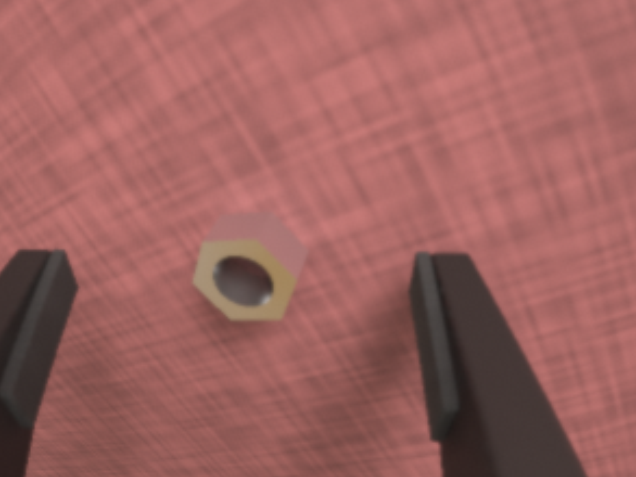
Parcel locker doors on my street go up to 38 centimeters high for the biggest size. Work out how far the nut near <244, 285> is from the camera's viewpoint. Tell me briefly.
Somewhere near 10.1 centimeters.
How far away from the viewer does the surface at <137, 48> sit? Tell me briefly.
8.4 centimeters from the camera.
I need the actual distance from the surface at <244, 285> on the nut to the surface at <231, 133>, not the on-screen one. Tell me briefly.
About 2.7 centimeters.
